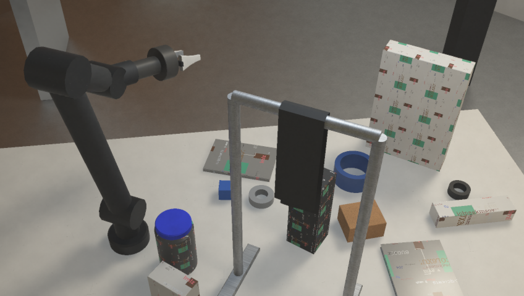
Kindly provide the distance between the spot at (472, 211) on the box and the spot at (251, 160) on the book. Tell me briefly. Somewhere around 55 cm.
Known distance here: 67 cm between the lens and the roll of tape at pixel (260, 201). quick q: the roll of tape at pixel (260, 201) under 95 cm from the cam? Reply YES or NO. YES
